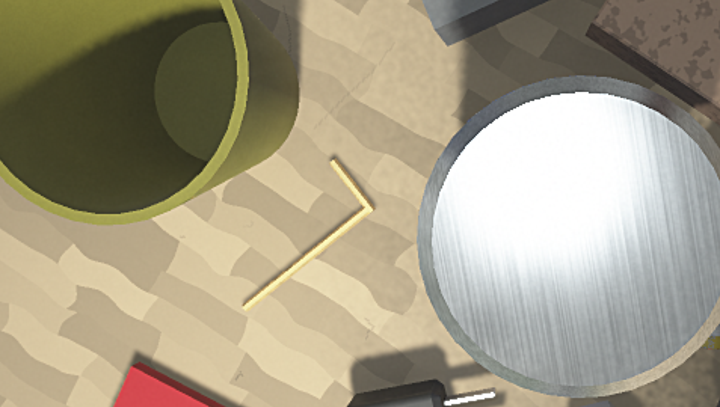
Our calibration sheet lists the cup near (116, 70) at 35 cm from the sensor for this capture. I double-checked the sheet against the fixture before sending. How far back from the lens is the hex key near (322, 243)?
Around 36.6 cm
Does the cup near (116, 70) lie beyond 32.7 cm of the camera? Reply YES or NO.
YES
